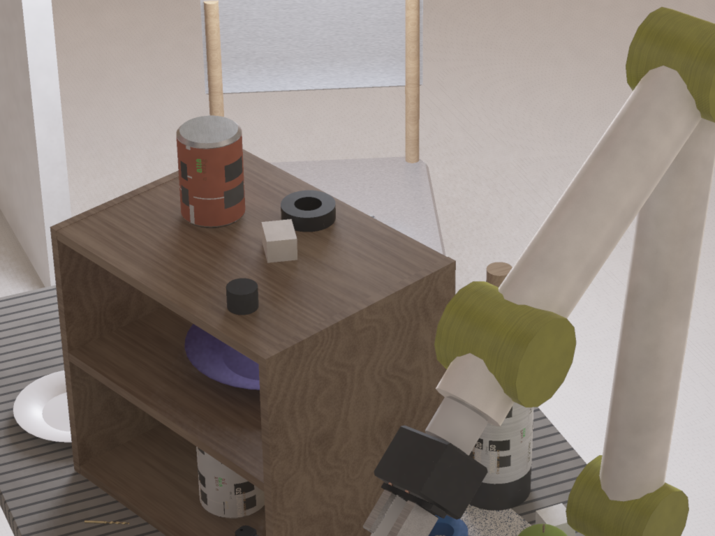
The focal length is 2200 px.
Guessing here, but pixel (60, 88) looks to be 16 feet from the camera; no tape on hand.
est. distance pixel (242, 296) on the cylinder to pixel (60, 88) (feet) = 11.1
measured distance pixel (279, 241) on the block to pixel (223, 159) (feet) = 0.4
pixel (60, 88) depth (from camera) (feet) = 18.5
